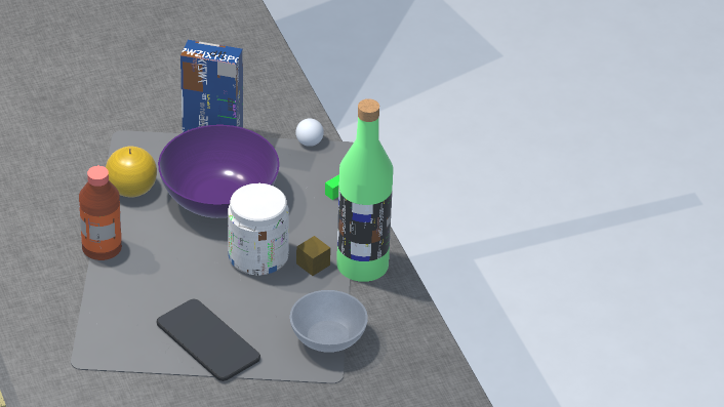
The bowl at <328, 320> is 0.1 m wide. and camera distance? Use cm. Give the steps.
Real size = 10.0 cm, as given
Opposite edges: (290, 321), (366, 321)
Apparent size = 366 - 290 = 76 px
Focal length ~ 2540 px
Depth = focal length * real size / apparent size = 2540 * 10.0 / 76 = 334.2 cm
